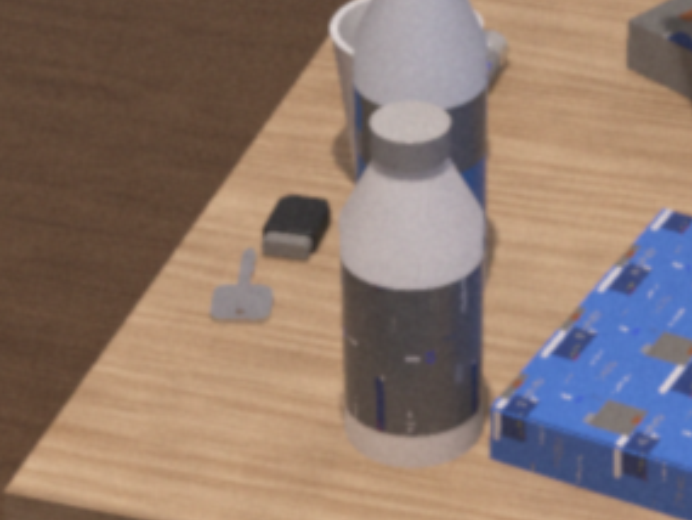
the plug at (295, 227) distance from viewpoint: 1.34 m
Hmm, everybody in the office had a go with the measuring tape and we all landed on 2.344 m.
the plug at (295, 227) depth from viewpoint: 2.344 m
